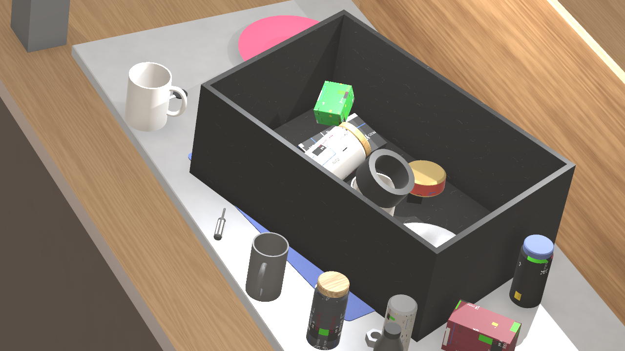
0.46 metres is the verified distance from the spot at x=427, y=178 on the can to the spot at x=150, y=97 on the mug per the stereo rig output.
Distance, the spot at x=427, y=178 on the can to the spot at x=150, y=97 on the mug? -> 0.46 metres
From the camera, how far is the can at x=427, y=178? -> 3.68 metres
